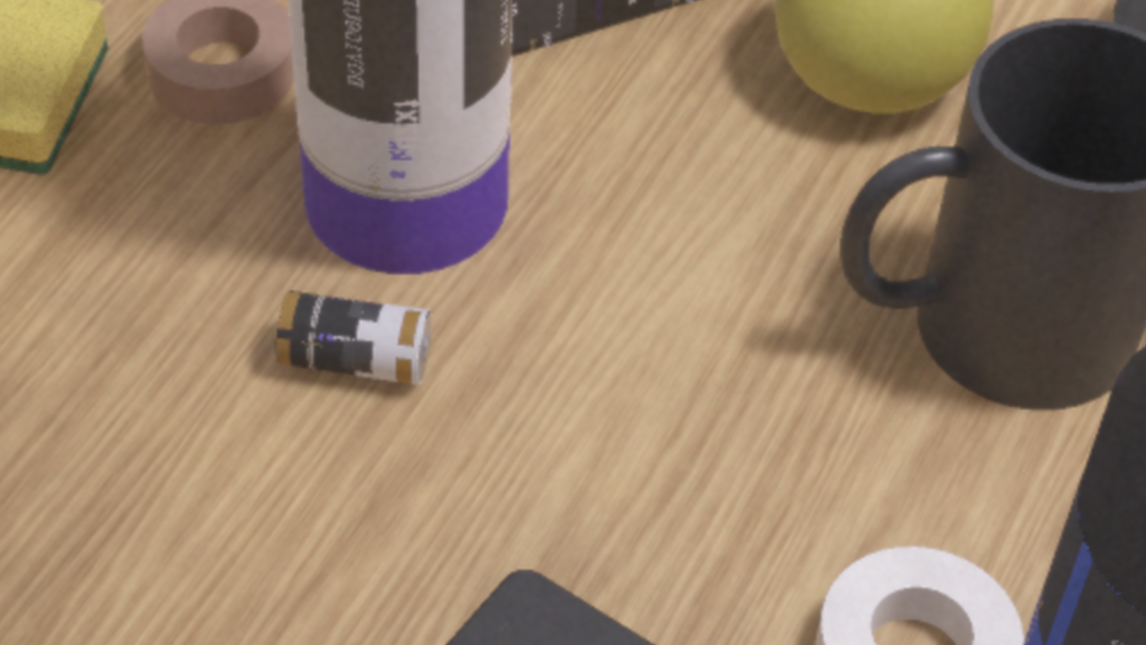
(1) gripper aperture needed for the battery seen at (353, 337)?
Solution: 2.6 cm.
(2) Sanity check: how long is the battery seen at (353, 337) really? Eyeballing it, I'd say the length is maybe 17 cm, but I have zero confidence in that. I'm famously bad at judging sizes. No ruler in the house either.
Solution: 5.3 cm.
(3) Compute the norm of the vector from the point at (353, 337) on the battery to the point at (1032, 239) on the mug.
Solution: 22.7 cm.
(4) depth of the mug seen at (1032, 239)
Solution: 74.2 cm.
